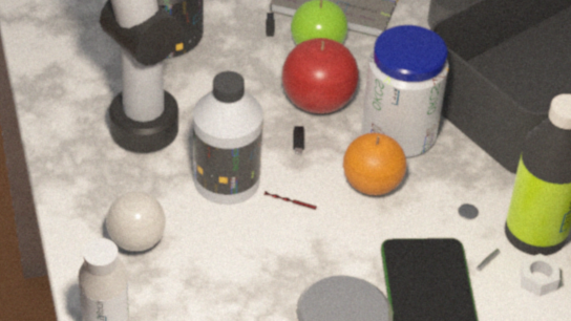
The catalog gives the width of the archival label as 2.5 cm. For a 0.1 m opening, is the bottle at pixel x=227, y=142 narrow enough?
Yes.
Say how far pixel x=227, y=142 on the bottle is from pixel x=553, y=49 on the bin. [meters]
0.42 m.
